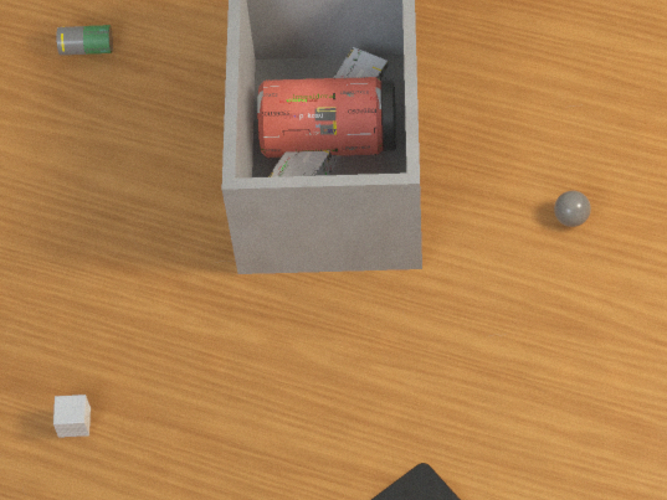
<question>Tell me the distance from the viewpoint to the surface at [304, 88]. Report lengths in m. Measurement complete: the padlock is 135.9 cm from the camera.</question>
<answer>2.09m.</answer>
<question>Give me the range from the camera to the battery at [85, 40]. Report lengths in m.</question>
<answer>2.22m.</answer>
